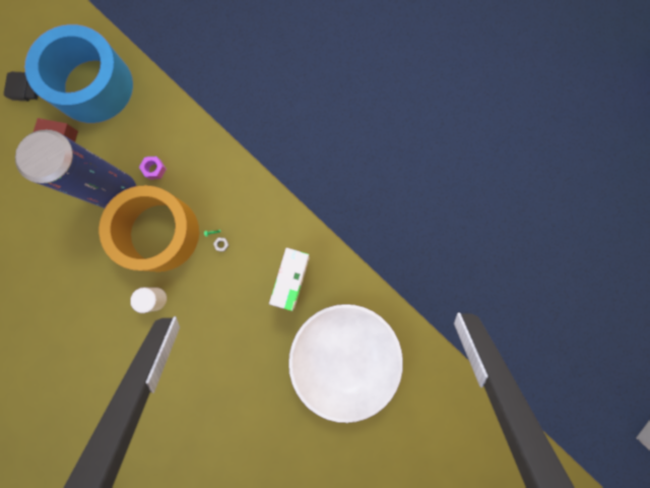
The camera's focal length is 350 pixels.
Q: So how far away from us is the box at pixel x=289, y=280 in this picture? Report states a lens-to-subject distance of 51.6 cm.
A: 51.6 cm
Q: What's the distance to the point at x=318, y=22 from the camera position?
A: 199.4 cm
